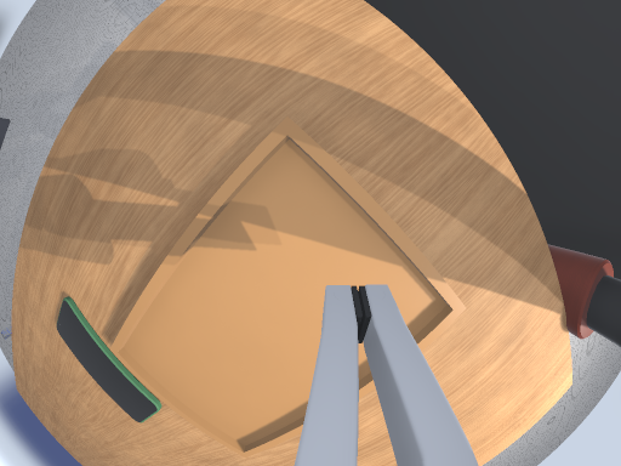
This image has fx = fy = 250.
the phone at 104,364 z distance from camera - 15.2 centimeters
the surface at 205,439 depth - 16.9 centimeters
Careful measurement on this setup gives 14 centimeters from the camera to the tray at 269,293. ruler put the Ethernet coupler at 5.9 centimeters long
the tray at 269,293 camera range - 14 centimeters
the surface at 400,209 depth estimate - 13.5 centimeters
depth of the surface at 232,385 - 15.1 centimeters
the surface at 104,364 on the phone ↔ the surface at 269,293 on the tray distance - 19.3 centimeters
